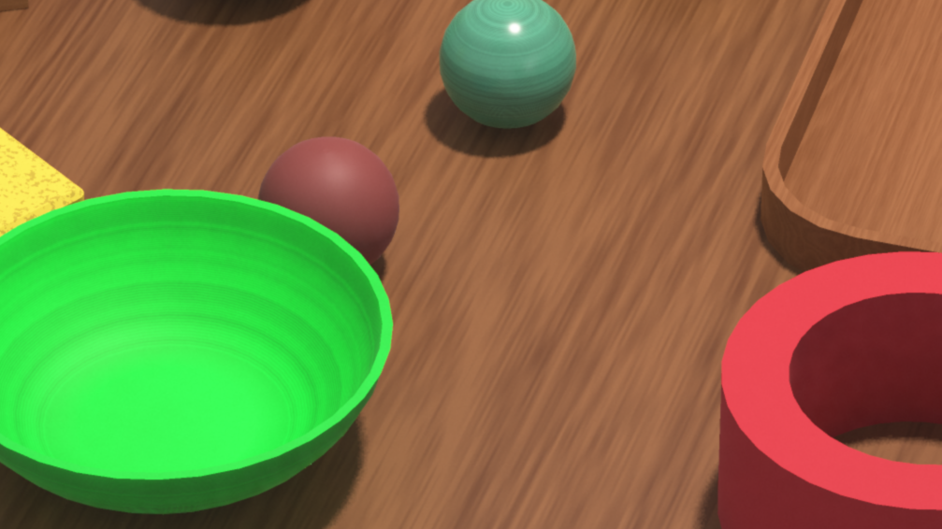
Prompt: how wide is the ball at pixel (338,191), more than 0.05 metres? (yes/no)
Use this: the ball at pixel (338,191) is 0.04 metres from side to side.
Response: No

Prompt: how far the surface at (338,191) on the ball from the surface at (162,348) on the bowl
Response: 0.07 metres

